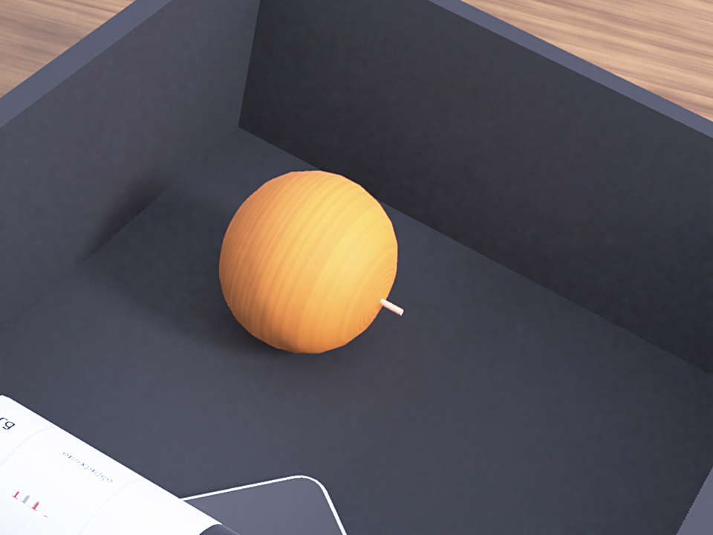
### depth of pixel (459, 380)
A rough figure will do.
70 centimetres

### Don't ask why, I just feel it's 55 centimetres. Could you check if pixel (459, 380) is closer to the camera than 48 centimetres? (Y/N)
N

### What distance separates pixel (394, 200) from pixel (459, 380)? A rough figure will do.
11 centimetres

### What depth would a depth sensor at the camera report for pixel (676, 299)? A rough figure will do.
72 centimetres

